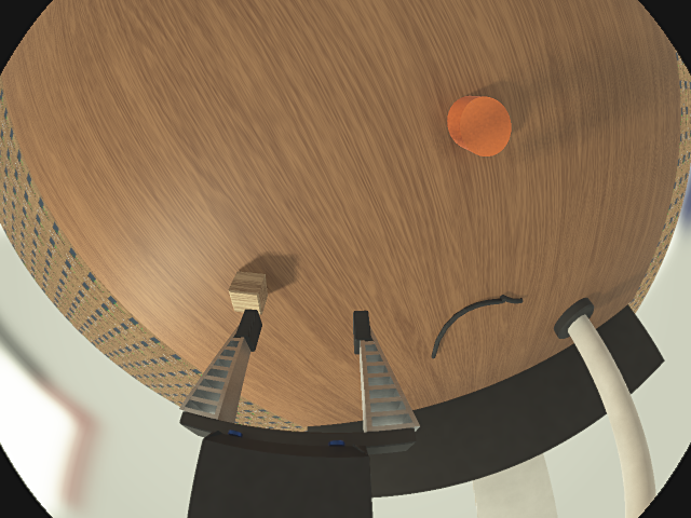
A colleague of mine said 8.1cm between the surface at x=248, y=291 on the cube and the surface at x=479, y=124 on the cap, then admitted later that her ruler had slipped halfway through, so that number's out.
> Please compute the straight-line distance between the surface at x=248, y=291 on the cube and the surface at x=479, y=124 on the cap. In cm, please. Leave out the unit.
21.6
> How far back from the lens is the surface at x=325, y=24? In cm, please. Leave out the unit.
10.1
